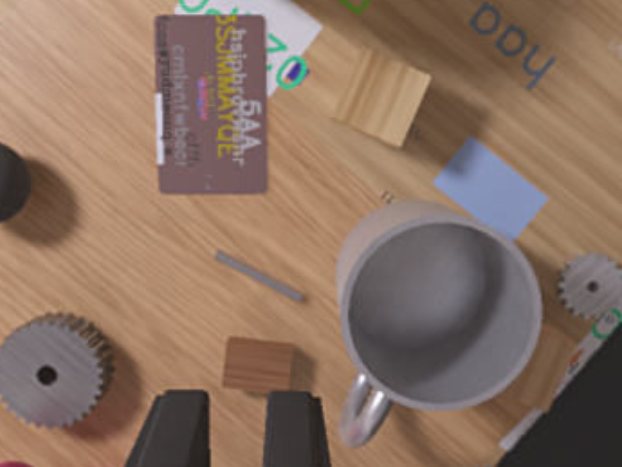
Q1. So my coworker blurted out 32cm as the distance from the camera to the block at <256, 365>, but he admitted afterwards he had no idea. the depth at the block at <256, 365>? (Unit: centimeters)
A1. about 36.1cm

